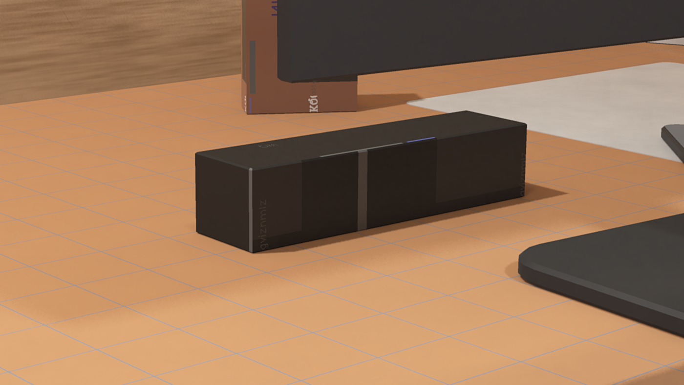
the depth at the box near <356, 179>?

Approx. 76 centimetres

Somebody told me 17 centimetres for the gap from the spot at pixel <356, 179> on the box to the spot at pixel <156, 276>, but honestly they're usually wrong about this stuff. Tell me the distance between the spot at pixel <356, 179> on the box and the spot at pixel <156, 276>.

Approx. 12 centimetres

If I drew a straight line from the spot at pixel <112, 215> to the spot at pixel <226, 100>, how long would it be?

Approx. 33 centimetres

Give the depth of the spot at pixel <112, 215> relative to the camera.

Approx. 79 centimetres

